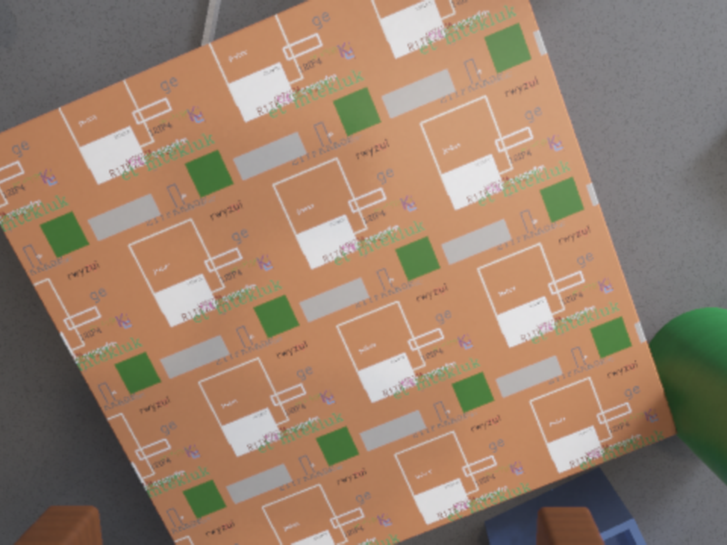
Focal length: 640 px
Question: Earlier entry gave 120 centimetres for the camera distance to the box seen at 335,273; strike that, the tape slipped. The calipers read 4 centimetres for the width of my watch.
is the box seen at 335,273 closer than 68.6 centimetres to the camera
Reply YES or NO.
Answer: YES.

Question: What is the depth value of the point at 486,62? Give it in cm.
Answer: 27.3 centimetres.

